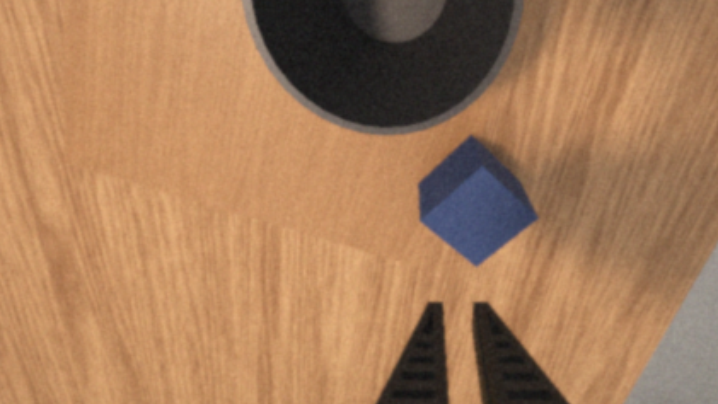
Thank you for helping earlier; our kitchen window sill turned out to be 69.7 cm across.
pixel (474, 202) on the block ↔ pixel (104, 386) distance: 36.9 cm.
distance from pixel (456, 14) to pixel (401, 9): 4 cm.
